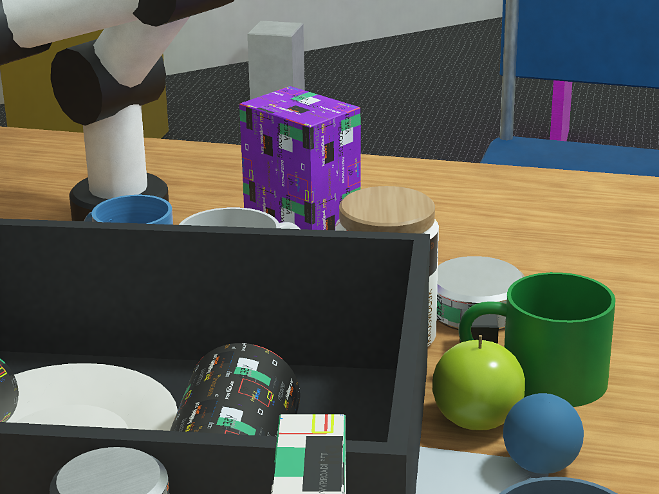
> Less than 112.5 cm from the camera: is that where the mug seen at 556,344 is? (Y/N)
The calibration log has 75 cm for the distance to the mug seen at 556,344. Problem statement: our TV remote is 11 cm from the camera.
Y
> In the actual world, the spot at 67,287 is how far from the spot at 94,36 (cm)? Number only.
214.7
